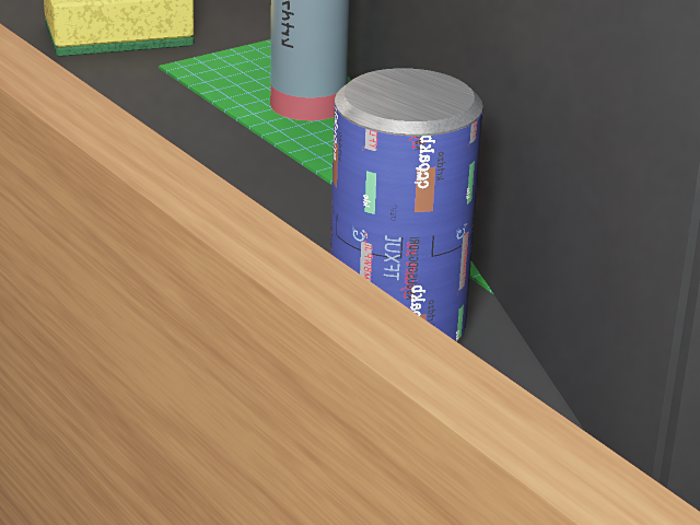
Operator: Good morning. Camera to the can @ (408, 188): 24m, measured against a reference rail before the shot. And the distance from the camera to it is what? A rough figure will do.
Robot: About 0.72m, going by the photo. Is 24m a typo?
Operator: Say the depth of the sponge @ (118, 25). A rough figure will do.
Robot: around 1.07m
